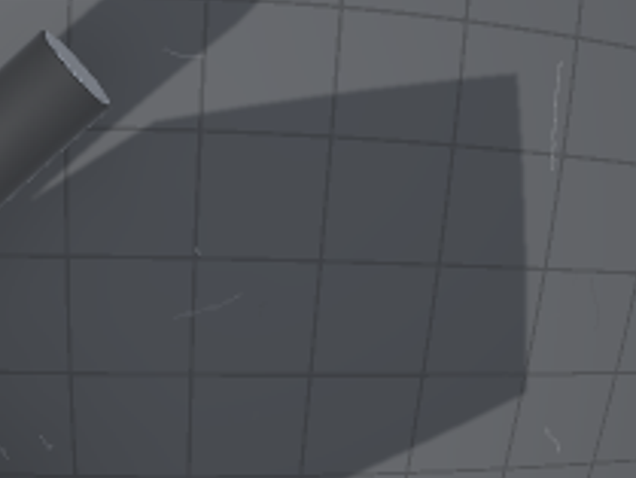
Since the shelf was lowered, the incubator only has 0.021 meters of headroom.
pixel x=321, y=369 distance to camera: 0.128 meters
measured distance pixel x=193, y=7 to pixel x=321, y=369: 0.06 meters
